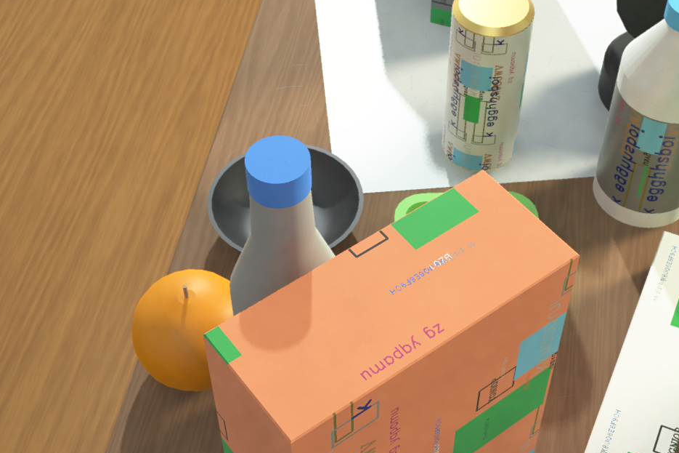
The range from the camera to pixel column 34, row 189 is 190.7 cm.
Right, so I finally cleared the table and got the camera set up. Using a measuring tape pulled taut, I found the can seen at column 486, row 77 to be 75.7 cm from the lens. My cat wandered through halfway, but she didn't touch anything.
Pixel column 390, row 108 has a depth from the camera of 87.5 cm.
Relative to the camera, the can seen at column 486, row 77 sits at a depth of 75.7 cm.
